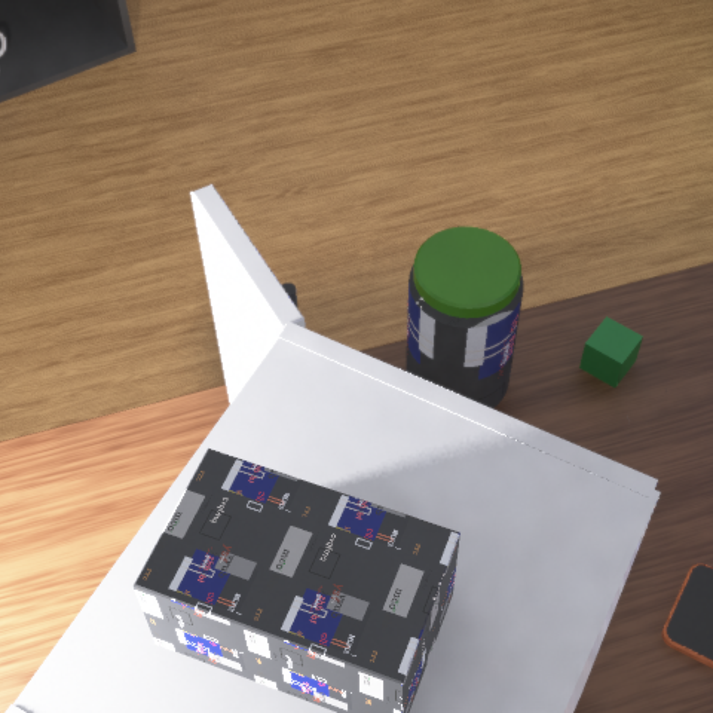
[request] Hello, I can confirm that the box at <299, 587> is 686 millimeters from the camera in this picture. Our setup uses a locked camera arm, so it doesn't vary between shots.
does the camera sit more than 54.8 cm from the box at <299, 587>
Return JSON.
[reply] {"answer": true}
